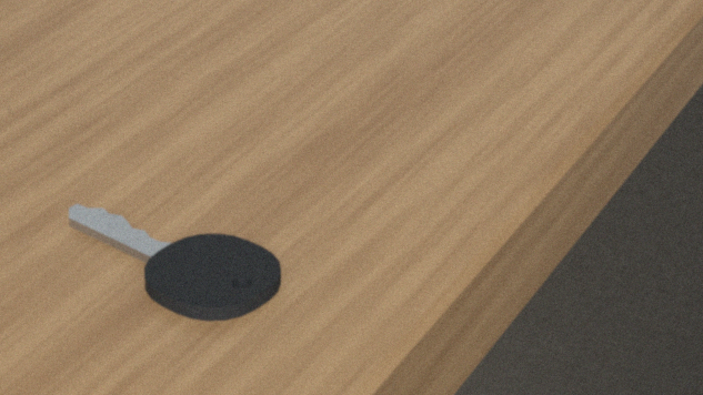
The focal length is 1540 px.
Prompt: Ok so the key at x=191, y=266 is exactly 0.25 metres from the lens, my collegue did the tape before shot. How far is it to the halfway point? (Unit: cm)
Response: 12.5 centimetres

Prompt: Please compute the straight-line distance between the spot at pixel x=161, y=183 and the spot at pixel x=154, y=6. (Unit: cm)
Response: 8.2 centimetres

